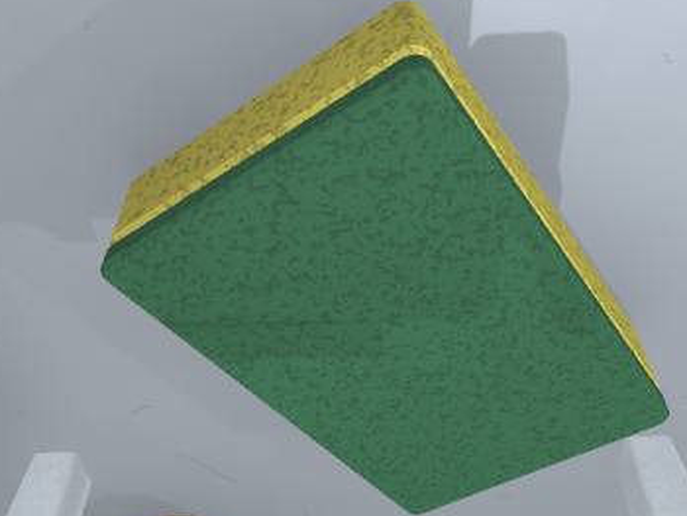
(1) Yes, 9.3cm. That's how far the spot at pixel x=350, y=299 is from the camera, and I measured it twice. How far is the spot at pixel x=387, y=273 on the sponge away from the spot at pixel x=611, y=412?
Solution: 4.5cm
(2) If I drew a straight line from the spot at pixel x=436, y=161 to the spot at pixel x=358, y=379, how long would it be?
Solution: 3.8cm
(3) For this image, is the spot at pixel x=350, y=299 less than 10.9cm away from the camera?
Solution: Yes
